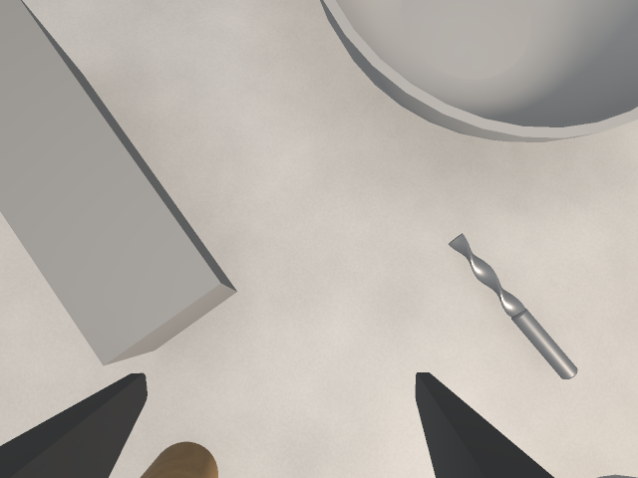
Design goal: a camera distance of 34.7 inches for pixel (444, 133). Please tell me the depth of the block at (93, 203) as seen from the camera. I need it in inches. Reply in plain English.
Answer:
The z-distance from the camera to the block at (93, 203) is 4.2 inches.
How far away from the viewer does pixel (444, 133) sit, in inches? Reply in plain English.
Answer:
Pixel (444, 133) is at a depth of 6.4 inches.
